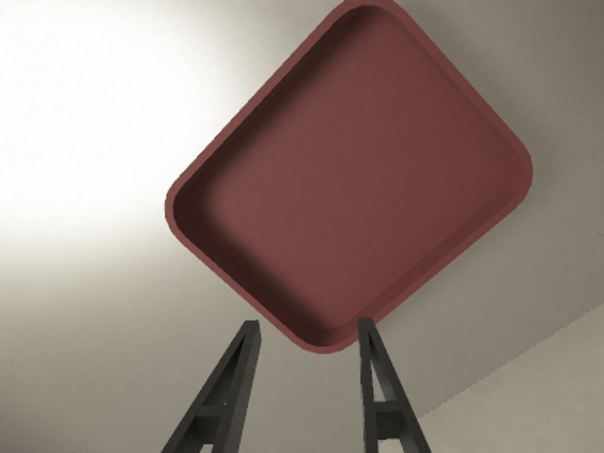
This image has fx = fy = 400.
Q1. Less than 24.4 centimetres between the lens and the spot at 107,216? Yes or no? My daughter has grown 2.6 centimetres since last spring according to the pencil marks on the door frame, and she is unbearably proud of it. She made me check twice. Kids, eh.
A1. No

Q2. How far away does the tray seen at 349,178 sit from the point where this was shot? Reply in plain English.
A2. Relative to the camera, the tray seen at 349,178 sits at a depth of 32.8 centimetres.

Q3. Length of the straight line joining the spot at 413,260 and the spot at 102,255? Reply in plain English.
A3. From the spot at 413,260 to the spot at 102,255 it is 28.3 centimetres.

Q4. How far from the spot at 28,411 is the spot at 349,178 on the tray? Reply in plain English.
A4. The distance from the spot at 349,178 on the tray to the spot at 28,411 is 41.8 centimetres.

